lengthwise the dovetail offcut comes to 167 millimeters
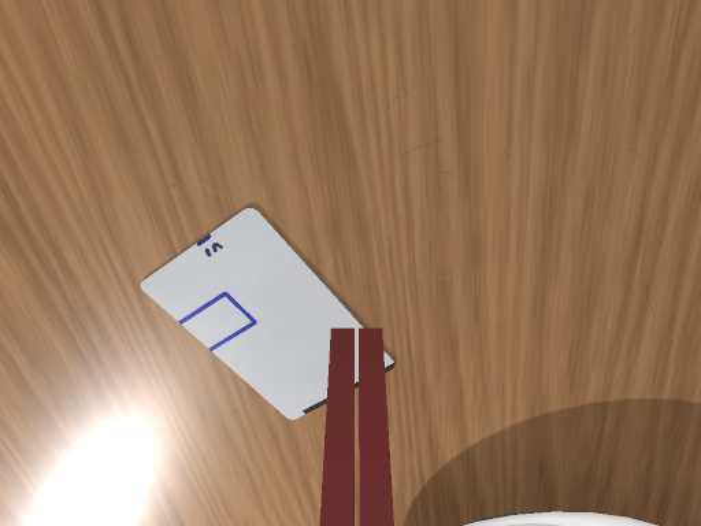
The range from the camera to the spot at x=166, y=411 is 223 millimeters.
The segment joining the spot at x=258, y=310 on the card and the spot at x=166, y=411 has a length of 69 millimeters.
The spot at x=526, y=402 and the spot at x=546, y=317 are 44 millimeters apart.
